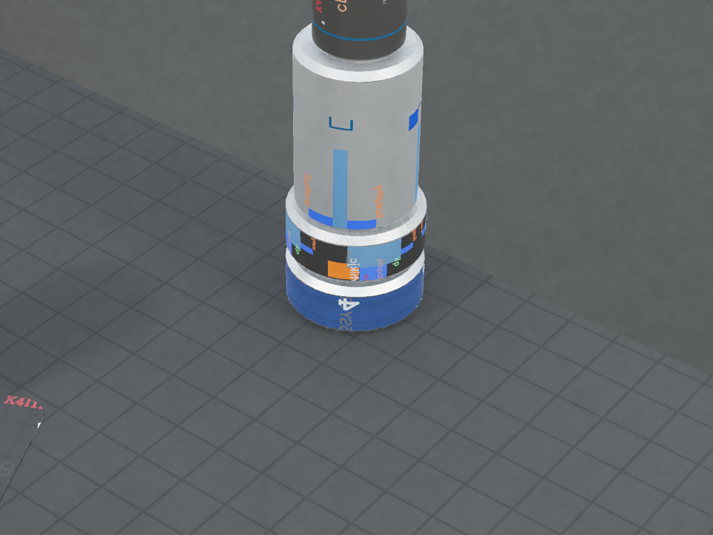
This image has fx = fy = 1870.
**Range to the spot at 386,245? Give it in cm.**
about 110 cm

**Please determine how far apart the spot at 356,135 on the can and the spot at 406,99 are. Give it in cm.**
about 3.5 cm

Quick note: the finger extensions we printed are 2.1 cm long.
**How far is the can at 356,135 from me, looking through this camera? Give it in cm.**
about 105.3 cm

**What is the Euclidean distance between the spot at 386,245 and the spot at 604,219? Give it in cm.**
about 155.8 cm

